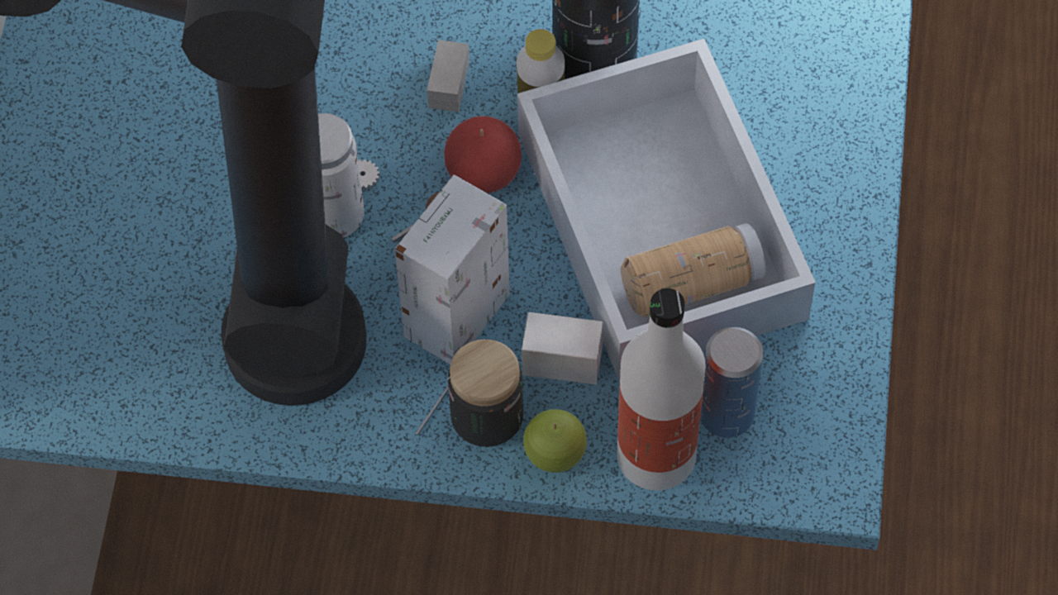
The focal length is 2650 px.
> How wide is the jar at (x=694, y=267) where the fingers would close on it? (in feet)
For the jar at (x=694, y=267), the width is 0.2 feet.
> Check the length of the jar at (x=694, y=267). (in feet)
The longest visible dimension of the jar at (x=694, y=267) is 0.5 feet.
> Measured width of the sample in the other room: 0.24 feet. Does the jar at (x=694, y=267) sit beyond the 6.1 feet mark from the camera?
yes
